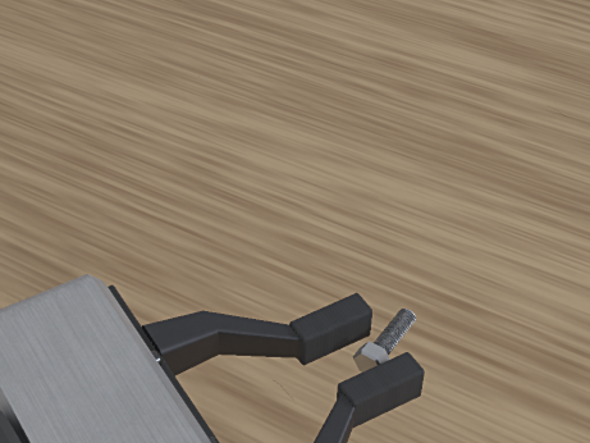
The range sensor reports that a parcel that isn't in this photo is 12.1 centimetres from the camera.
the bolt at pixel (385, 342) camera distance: 36.7 centimetres
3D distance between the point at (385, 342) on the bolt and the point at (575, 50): 42.3 centimetres
